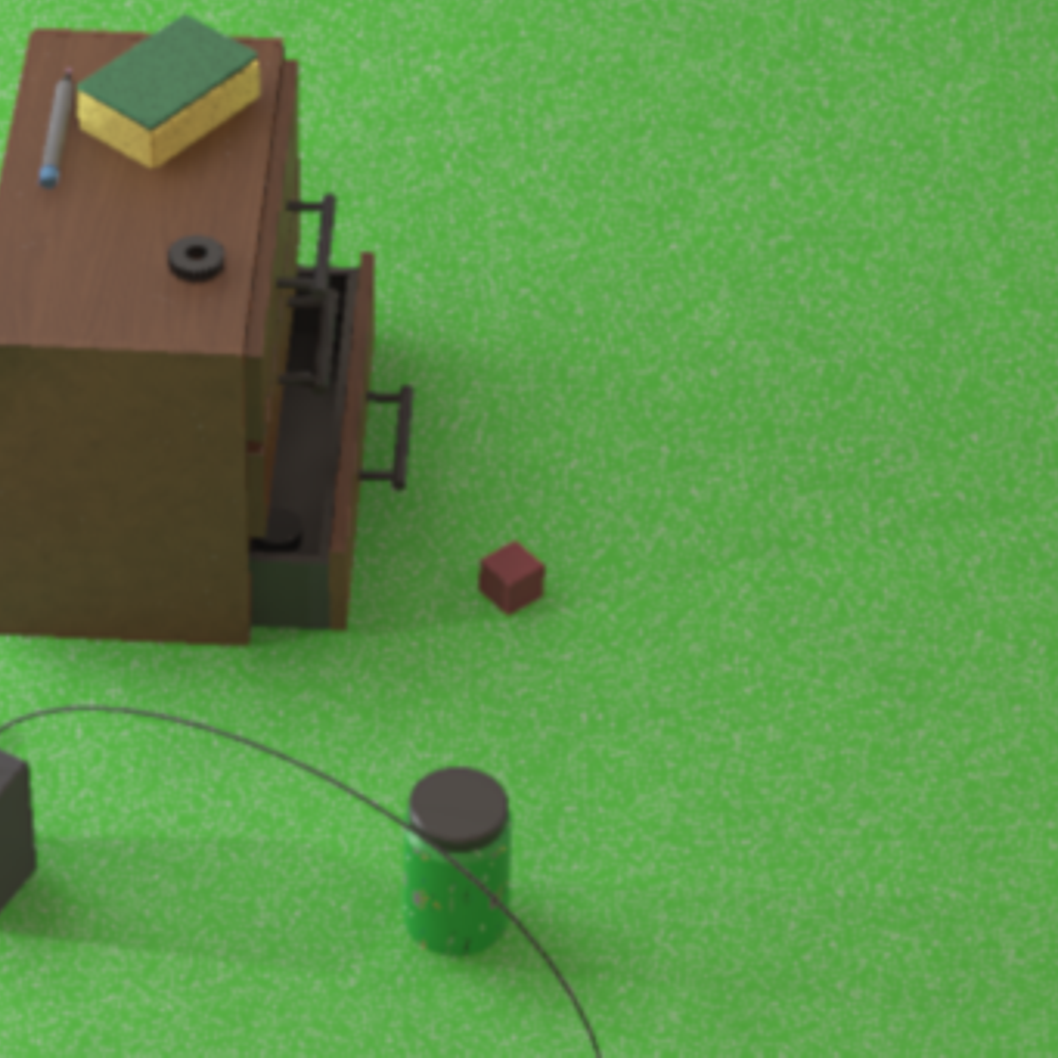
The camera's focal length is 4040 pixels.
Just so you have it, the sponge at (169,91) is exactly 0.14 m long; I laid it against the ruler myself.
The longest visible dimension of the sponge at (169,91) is 0.14 m.
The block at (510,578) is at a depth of 3.31 m.
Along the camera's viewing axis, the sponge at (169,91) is 3.26 m out.
